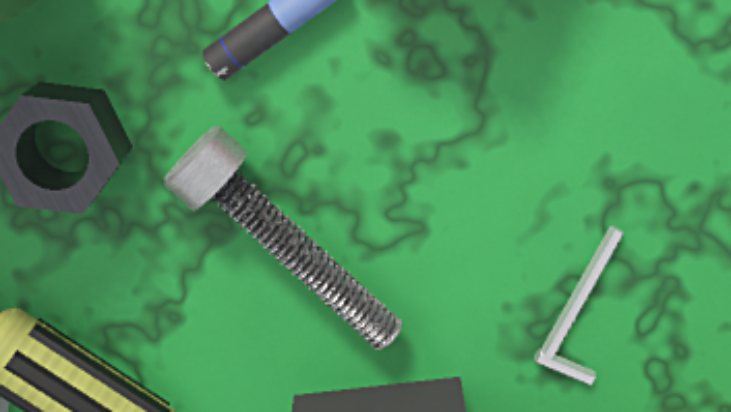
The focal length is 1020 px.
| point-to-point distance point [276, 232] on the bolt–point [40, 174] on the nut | 2.7 inches. |
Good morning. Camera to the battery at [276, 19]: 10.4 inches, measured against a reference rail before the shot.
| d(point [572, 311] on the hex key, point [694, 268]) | 1.5 inches. |
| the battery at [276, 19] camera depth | 10.4 inches. |
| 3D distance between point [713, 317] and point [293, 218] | 5 inches. |
